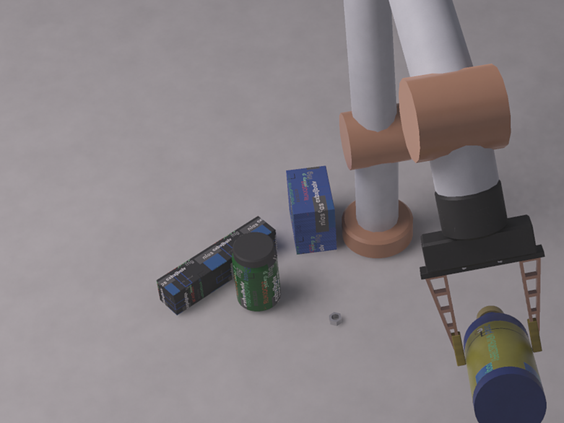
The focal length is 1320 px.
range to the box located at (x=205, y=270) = 1.81 metres
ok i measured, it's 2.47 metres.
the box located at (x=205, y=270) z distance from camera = 2.47 metres
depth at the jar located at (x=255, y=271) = 2.38 metres
